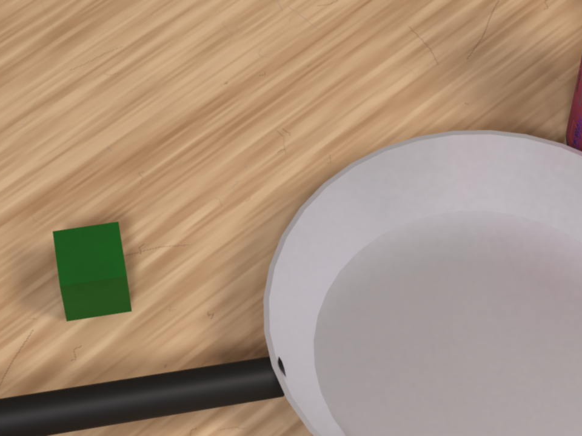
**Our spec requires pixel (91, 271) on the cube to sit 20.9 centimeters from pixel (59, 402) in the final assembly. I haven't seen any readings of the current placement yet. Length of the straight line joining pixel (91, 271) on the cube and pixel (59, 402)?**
10.1 centimeters.

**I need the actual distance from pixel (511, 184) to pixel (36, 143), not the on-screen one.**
28.1 centimeters.

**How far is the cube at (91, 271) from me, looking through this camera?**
96.5 centimeters.

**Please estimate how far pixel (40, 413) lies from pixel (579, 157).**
33.5 centimeters.

